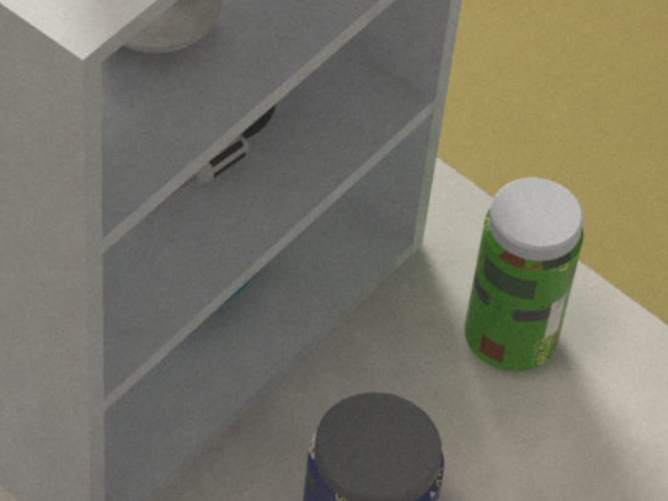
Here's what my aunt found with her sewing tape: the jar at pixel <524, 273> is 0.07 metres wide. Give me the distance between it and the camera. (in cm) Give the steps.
True size ≈ 7.0 cm (your figure)
Endpoints: (476, 265), (571, 284)
Apparent size = √((571 - 476)² + (284 - 265)²) = 97 px
Focal length ≈ 2410 px
Depth = focal length × true size / apparent size = 2410 × 7.0 / 97 = 173.9 cm
